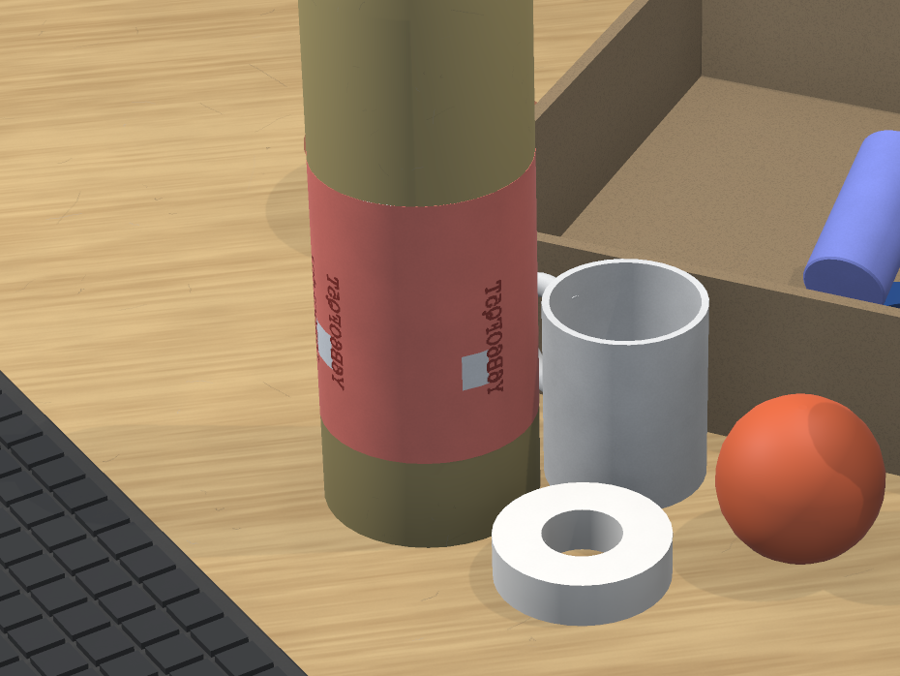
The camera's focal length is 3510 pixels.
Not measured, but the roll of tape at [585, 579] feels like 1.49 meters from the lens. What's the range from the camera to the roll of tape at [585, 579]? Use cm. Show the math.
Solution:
Actual size ≈ 6.9 cm
Edges: (492, 553), (672, 553)
Size in pixels = 672 − 492 = 180 px
Depth = focal length × actual size / size in pixels = 3510 × 6.9 / 180 = 134.6 cm
